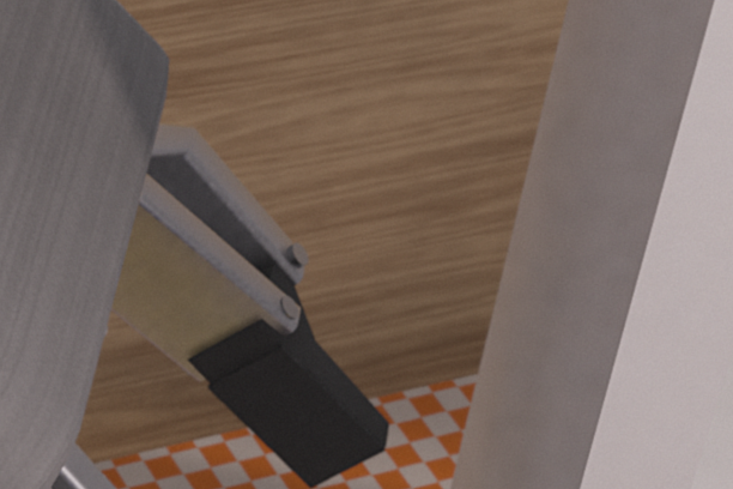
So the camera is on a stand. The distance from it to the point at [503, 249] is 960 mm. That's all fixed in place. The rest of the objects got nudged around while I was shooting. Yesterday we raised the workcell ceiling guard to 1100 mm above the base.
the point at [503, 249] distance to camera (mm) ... 960
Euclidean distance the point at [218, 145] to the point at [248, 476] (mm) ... 93
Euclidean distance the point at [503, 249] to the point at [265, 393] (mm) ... 398
